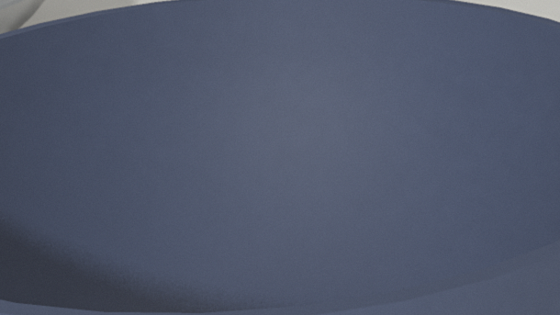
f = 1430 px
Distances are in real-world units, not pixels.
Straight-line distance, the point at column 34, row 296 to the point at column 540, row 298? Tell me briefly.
Somewhere around 0.128 meters.
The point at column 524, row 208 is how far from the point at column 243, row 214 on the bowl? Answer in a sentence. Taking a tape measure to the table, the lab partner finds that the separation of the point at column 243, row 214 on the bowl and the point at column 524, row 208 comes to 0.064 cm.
It looks closer to 0.064 meters, so I'd double-check that 0.064 cm.
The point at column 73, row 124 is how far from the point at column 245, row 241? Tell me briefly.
Roughly 0.044 meters.
